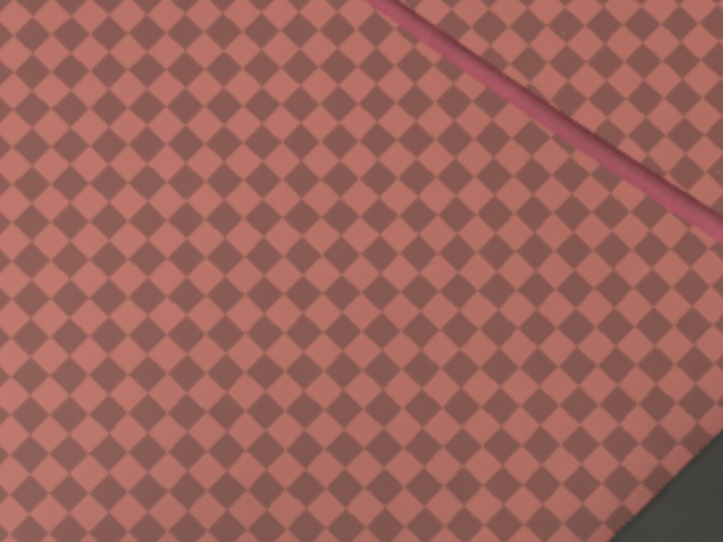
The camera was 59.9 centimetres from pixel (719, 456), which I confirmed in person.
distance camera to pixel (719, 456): 59.9 centimetres.
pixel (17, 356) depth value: 61.5 centimetres.
